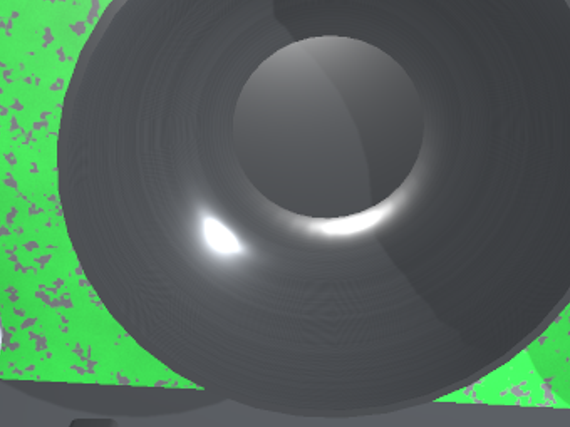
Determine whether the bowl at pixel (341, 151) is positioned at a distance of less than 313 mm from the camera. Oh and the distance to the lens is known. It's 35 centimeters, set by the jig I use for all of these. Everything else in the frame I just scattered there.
No.
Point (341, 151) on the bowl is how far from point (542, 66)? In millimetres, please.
Approximately 94 mm.
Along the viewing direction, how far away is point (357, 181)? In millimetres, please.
Approximately 356 mm.
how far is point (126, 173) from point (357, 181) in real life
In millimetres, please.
Approximately 104 mm.
